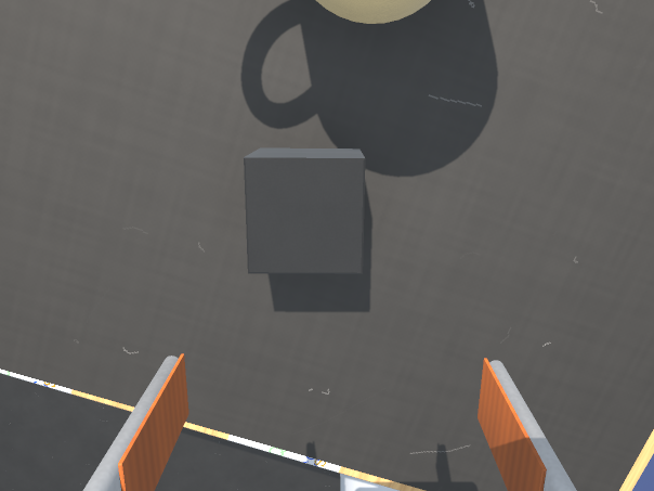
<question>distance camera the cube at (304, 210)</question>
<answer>about 22.2 centimeters</answer>
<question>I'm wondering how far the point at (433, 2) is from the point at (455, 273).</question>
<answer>about 14.2 centimeters</answer>
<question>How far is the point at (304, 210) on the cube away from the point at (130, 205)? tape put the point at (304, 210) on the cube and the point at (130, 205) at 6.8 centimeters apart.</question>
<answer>6.8 centimeters</answer>
